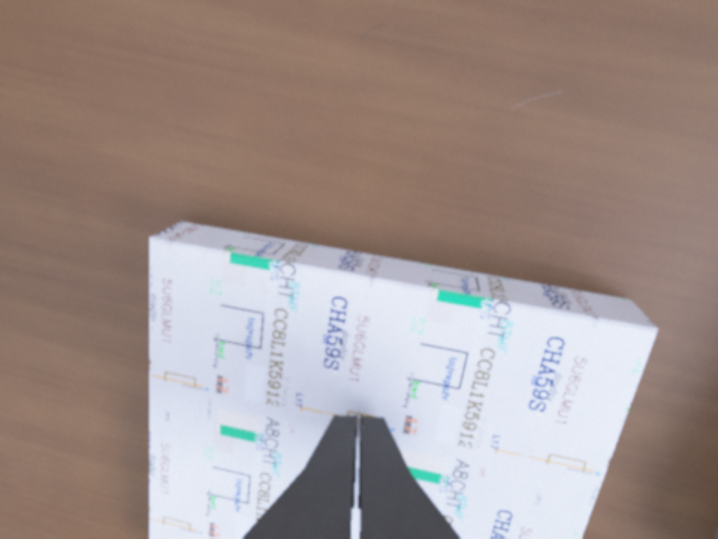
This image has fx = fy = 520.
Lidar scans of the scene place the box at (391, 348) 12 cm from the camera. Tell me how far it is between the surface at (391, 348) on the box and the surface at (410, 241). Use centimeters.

2.7 cm

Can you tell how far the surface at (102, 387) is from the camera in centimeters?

15.8 cm

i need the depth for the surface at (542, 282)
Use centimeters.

12.8 cm

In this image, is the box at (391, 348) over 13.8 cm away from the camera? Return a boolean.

false

